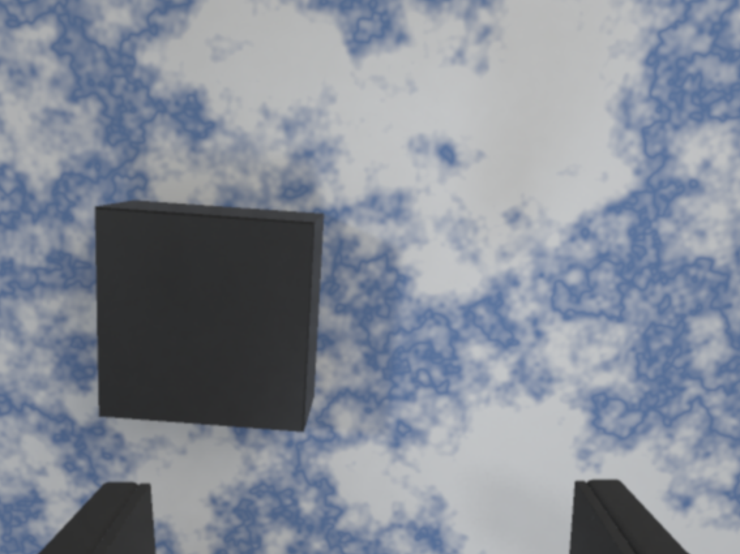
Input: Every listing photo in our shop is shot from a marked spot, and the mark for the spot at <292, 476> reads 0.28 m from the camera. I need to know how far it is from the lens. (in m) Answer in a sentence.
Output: No need to estimate: it's 0.28 m.
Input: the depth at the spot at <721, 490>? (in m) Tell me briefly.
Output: 0.276 m from the camera.
